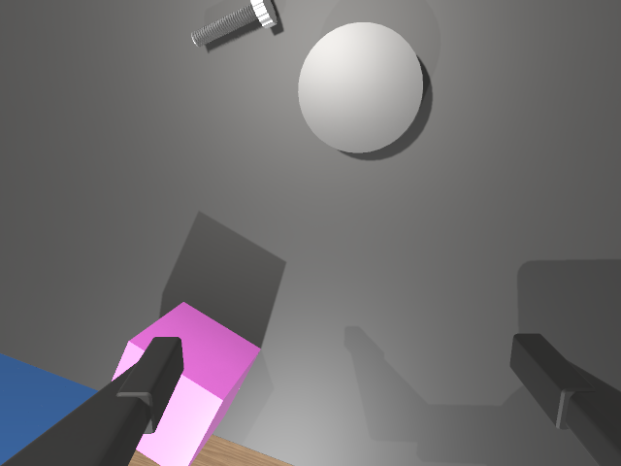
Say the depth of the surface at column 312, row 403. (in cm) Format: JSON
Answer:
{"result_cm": 27.7}
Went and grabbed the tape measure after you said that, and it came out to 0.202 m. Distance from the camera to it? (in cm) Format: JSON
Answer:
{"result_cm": 20.2}
